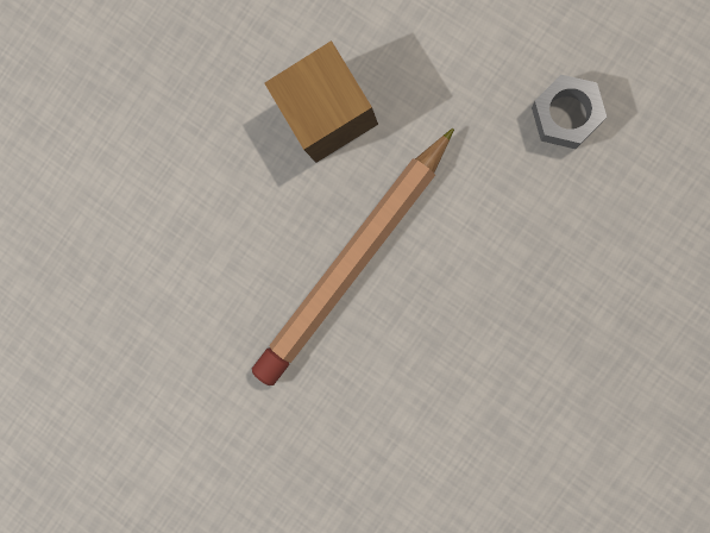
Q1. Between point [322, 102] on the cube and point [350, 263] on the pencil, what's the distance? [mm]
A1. 51 millimetres

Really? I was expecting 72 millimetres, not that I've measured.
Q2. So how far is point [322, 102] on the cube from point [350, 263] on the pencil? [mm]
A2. 51 millimetres

